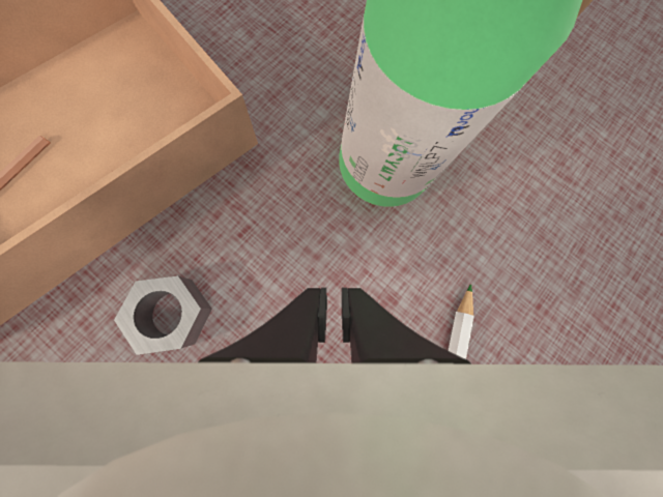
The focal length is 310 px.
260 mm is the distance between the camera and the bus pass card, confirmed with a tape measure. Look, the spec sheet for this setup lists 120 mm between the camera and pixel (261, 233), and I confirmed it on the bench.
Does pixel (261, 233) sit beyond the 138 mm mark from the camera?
no

